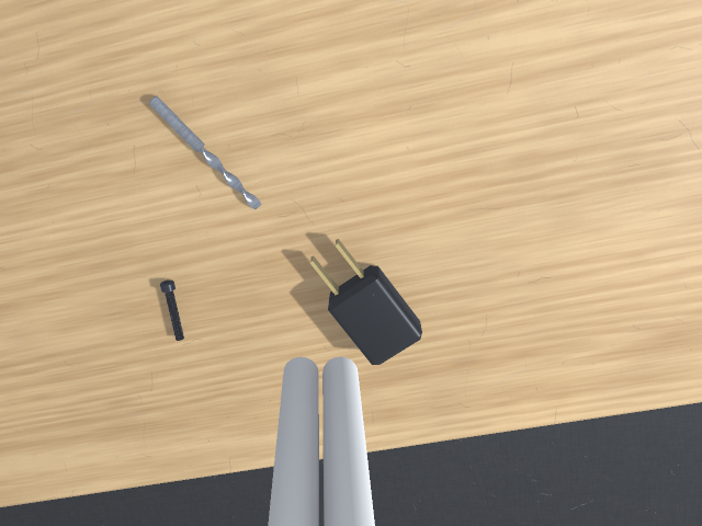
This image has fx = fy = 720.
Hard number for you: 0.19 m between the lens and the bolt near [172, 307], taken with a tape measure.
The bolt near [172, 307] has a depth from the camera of 0.19 m.
